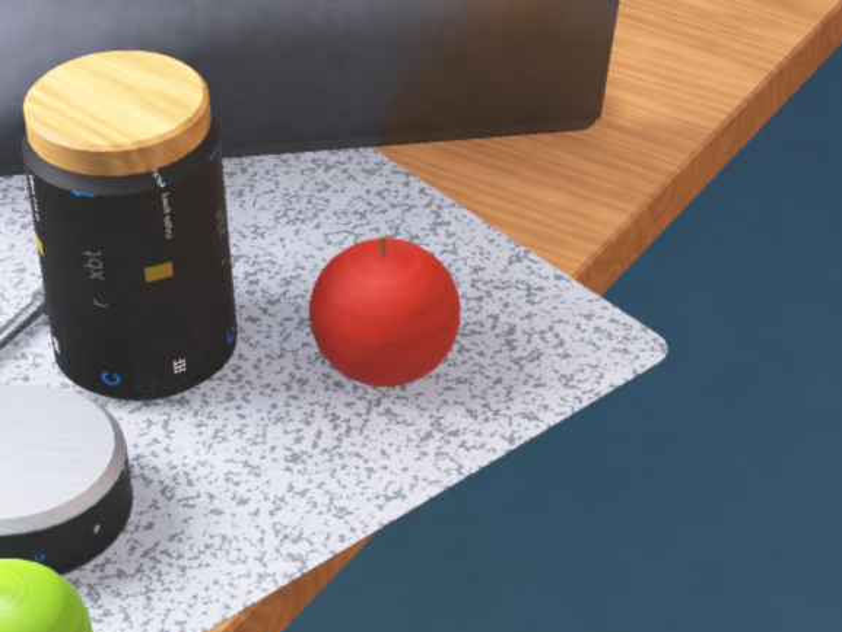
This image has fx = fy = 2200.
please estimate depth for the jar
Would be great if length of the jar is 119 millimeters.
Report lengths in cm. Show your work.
Real size ≈ 14.2 cm
Endpoints: (107, 53), (161, 398)
Apparent size = √((161 − 107)² + (398 − 53)²) = 349 px
Depth = focal length × real size ÷ apparent size = 2200 × 14.2 ÷ 349 = 89.5 cm
